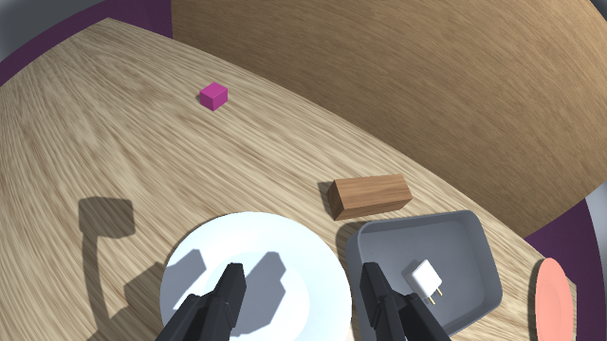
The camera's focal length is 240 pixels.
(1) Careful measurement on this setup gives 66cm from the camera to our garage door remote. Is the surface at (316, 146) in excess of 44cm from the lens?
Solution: no
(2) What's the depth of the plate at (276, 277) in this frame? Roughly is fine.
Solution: 24cm
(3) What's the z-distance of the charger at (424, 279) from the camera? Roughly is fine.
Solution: 25cm
